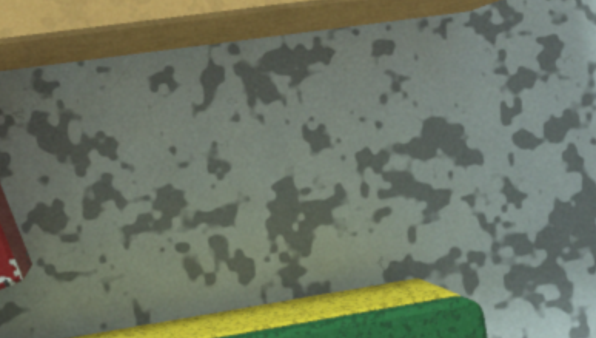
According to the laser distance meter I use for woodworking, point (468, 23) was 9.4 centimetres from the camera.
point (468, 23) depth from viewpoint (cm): 9.4
